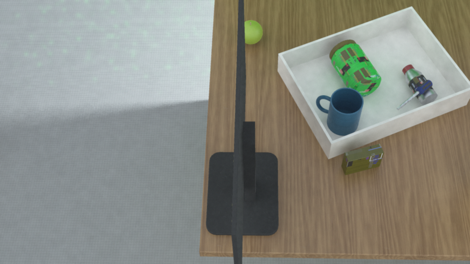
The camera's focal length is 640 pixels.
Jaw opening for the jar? 0.08 m.
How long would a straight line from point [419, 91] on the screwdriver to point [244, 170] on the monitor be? 0.53 m.
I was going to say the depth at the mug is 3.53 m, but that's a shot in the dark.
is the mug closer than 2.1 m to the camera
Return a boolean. True
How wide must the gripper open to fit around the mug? 0.09 m.
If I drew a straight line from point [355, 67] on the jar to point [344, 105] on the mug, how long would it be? 0.1 m.
